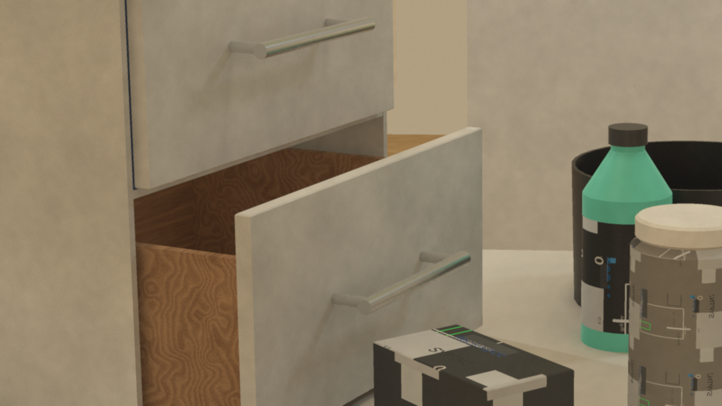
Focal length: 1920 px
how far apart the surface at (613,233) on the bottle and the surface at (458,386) 0.29 metres
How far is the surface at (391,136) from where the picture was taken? 6 metres
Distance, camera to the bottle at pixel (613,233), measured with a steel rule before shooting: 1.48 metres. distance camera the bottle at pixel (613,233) 1.48 metres
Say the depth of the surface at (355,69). 1.49 metres
